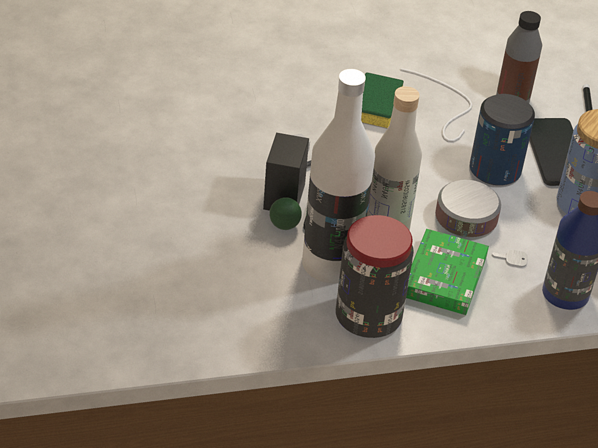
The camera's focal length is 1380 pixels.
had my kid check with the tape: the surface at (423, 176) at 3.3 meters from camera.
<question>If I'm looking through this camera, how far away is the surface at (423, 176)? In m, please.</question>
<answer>3.3</answer>
